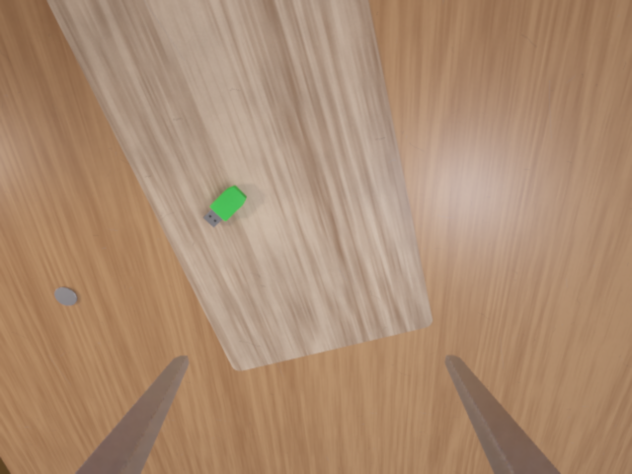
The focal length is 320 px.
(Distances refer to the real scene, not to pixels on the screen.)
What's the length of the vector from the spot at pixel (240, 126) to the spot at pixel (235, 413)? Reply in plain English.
It's about 30 cm.
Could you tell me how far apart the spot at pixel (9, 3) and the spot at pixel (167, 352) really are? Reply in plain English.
30 cm or so.
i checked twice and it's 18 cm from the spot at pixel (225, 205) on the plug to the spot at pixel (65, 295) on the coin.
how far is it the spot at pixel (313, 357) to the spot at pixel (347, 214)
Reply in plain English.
Straight line: 15 cm.
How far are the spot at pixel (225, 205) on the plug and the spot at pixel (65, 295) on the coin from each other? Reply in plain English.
It's 18 cm.
